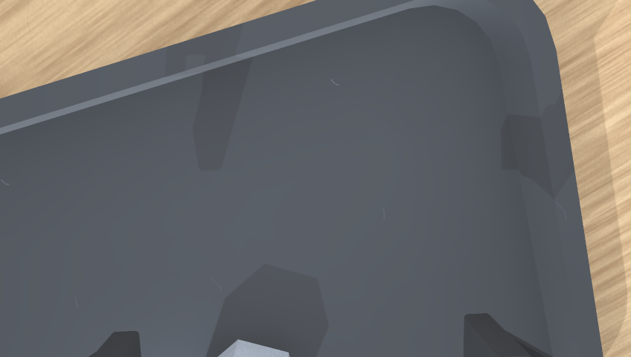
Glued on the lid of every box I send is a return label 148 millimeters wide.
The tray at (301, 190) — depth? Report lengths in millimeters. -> 136 millimeters
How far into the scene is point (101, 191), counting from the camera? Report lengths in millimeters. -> 134 millimeters
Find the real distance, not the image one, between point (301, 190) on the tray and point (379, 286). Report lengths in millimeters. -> 44 millimeters
